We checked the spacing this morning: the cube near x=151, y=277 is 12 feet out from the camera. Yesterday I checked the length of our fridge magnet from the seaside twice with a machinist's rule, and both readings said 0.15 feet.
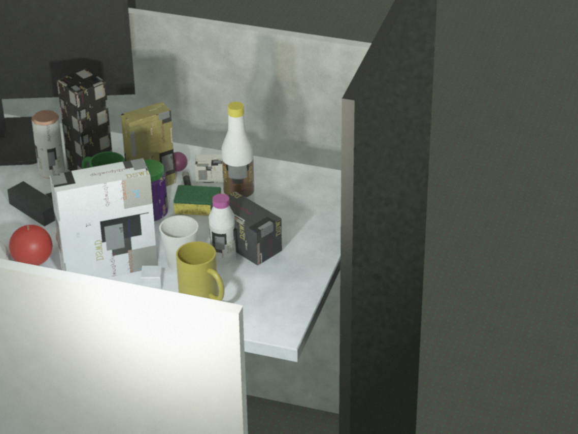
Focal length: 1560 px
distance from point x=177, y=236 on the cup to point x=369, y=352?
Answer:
1.8 feet
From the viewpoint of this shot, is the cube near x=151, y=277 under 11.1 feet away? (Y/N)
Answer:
N
